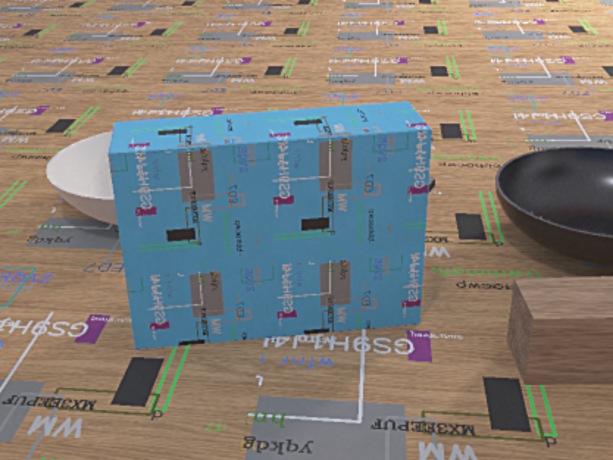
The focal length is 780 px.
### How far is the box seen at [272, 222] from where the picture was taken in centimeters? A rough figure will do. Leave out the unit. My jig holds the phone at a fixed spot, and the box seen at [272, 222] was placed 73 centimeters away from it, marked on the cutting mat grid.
73

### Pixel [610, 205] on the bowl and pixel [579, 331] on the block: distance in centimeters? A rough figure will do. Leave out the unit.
37

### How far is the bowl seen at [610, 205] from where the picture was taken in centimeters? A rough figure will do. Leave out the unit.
102

